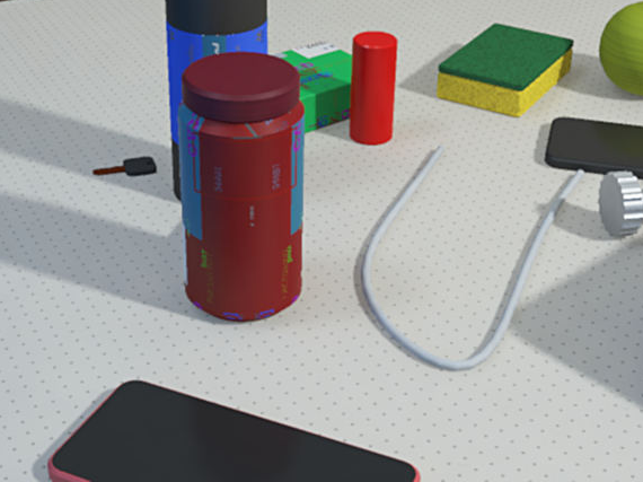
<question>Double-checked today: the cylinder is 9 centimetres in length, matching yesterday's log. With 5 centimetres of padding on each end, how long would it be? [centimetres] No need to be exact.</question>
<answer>19 centimetres.</answer>
